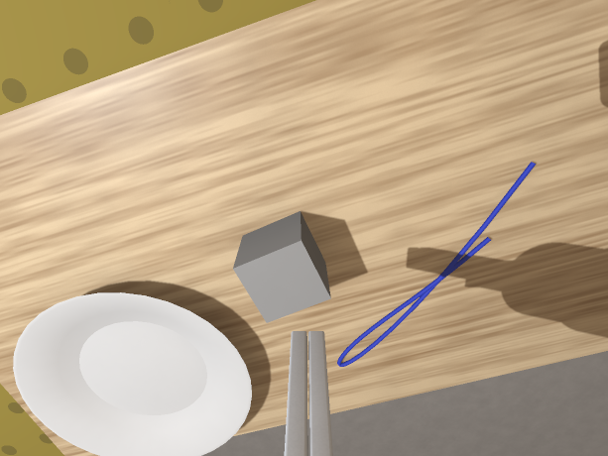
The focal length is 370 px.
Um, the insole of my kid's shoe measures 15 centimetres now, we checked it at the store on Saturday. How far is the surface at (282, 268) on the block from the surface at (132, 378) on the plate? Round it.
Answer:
21 centimetres
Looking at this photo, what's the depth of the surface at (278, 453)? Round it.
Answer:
180 centimetres
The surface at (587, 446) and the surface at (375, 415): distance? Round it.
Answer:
108 centimetres
